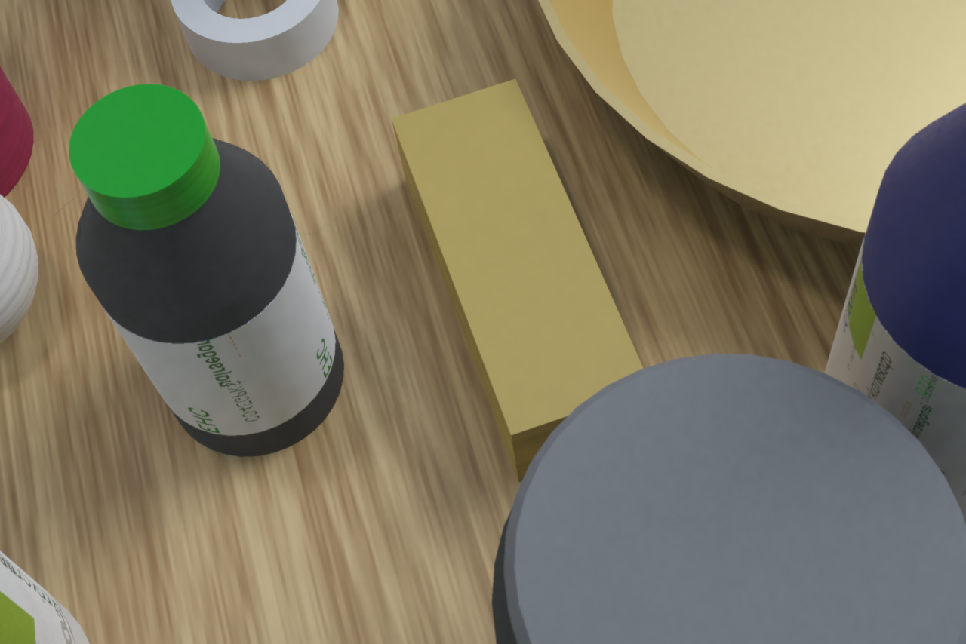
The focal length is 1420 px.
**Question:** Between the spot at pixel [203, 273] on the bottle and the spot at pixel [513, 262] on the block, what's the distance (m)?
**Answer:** 0.094 meters.

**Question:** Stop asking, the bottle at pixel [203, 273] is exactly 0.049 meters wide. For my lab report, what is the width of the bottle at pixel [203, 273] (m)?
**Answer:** 0.049 meters.

